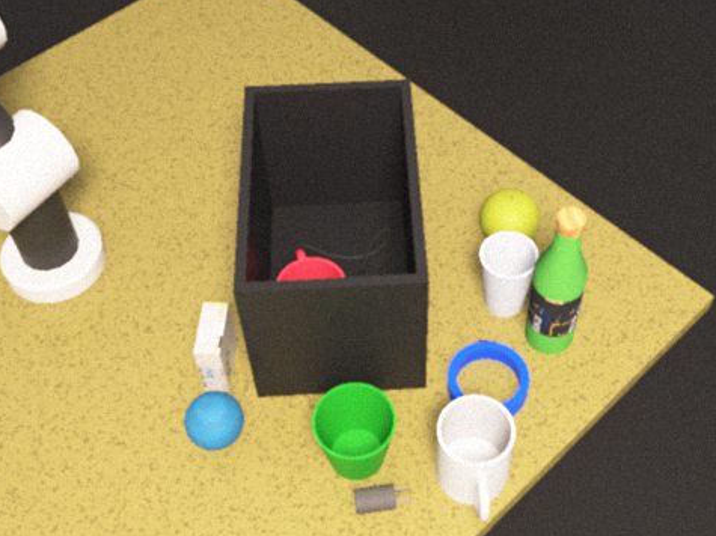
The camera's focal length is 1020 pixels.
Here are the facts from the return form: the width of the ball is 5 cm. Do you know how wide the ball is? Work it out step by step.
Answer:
Actual span = 5.0 cm, as given
So the width is 5.0 cm.
